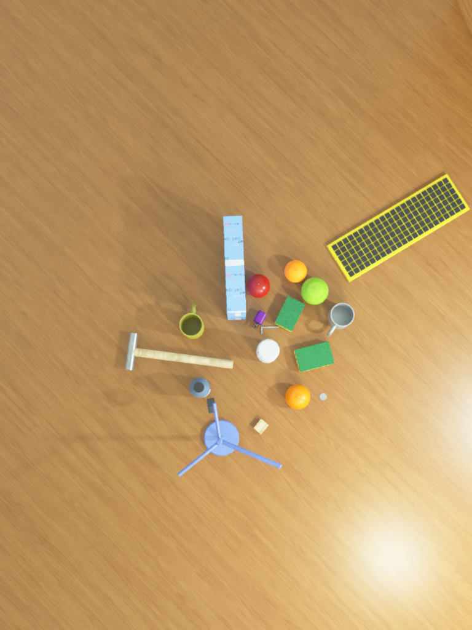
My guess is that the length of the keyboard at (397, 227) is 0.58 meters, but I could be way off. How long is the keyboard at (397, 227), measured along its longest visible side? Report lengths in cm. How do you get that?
Depth ≈ 245.6 cm
Opposite edges: (338, 263), (458, 191)
Apparent span = √((458 - 338)² + (263 - 191)²) = 140 px
Focal length ≈ 810 px
True span = depth · apparent span / focal length = 245.6 · 140 / 810 = 42.4 cm
